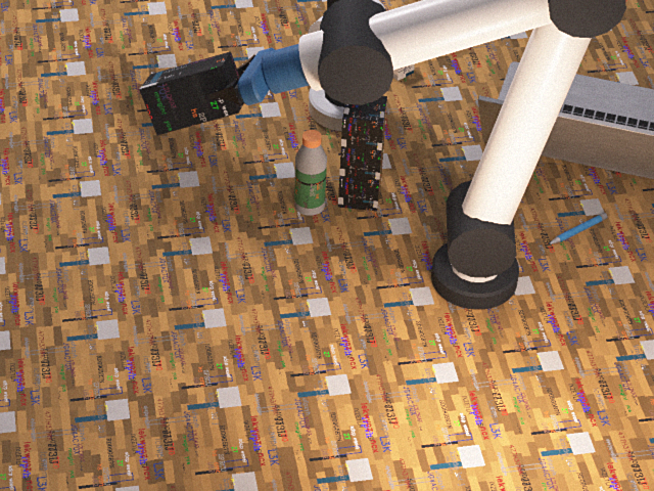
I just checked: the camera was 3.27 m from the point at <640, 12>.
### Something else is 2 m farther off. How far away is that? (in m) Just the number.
5.27

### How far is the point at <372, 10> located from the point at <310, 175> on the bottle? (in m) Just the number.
0.43

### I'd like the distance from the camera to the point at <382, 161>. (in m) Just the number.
2.84

